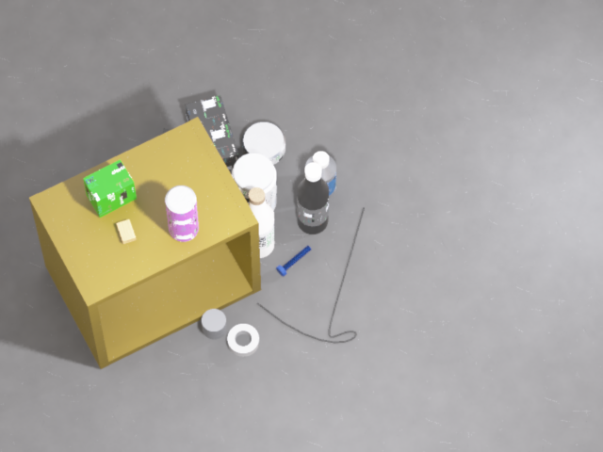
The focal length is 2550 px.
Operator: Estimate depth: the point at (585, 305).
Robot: 4.82 meters
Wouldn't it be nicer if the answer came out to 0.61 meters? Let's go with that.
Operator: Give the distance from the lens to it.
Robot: 4.82 meters
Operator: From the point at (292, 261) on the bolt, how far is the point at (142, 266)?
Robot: 0.43 meters
